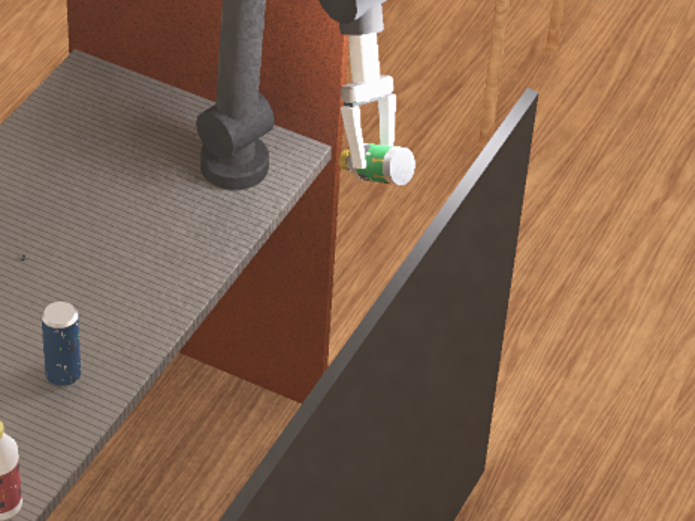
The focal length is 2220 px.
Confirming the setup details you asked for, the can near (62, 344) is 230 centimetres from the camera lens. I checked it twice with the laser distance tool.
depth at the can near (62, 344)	230 centimetres
